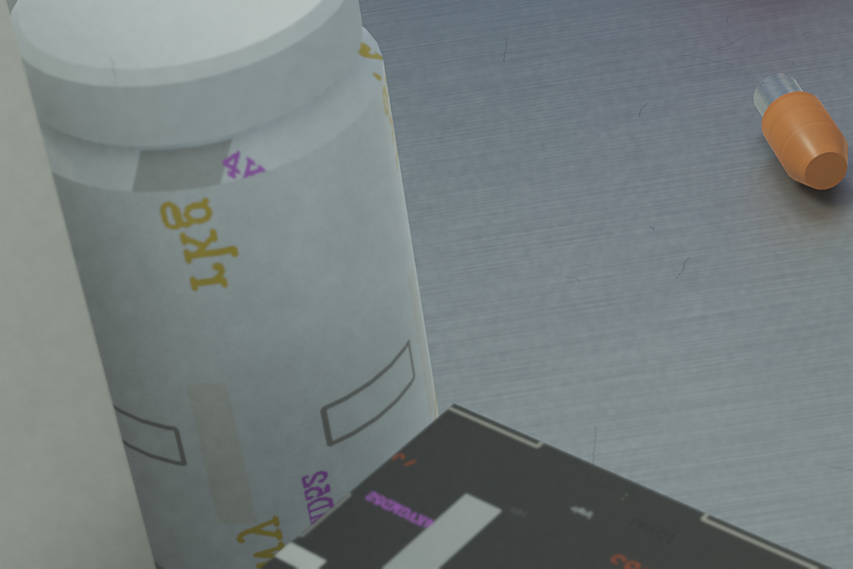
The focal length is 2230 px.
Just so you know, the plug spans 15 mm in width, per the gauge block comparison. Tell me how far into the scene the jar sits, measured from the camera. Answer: It's 365 mm away.
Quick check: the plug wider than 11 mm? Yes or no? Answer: Yes
